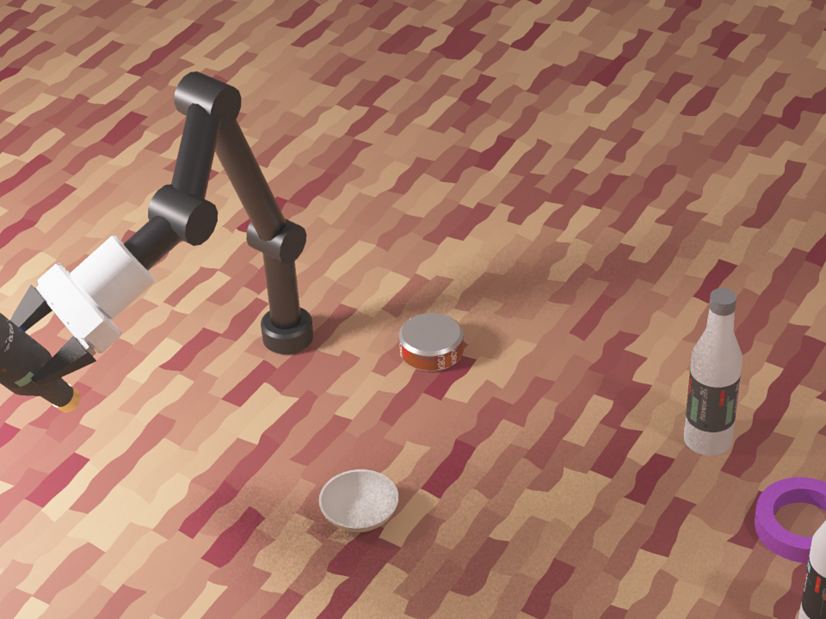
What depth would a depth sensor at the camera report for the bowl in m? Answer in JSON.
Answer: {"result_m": 2.01}
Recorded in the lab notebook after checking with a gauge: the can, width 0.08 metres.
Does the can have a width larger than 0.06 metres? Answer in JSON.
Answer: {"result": true}
